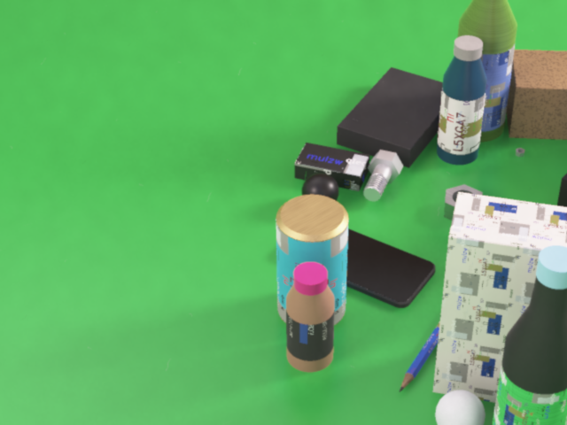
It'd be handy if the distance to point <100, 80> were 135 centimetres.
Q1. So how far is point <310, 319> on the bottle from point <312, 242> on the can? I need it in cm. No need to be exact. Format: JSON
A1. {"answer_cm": 7}

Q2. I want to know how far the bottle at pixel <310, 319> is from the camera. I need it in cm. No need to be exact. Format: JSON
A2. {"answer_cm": 108}

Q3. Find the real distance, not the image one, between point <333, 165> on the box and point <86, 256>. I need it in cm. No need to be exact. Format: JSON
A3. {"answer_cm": 28}

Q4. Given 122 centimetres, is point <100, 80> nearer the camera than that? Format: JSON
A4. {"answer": false}

